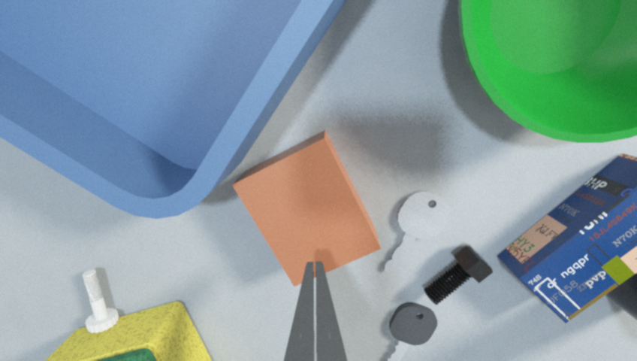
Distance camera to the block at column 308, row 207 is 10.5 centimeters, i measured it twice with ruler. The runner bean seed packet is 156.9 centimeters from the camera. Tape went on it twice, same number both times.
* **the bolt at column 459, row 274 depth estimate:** 11.9 centimeters.
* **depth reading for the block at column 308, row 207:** 10.5 centimeters.
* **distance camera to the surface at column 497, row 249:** 12.5 centimeters.
